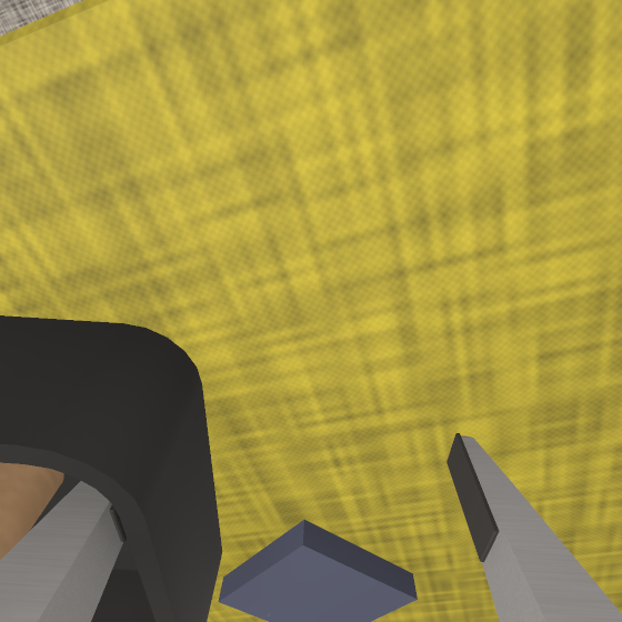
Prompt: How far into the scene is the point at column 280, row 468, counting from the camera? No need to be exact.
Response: Close to 13cm.

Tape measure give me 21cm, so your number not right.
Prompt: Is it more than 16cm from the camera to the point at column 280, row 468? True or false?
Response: True.

